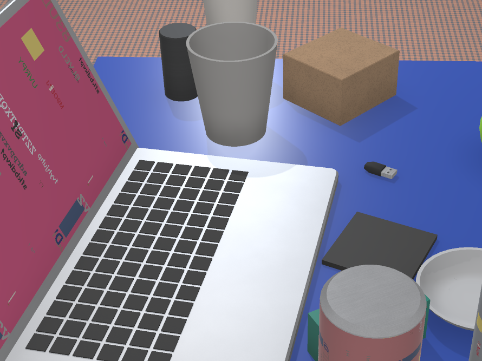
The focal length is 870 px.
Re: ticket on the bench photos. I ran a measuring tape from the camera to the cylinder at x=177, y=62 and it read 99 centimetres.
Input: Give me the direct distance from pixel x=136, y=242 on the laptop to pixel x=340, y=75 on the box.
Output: 30.5 centimetres
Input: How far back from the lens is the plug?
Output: 88.6 centimetres
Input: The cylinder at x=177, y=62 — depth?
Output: 99 centimetres
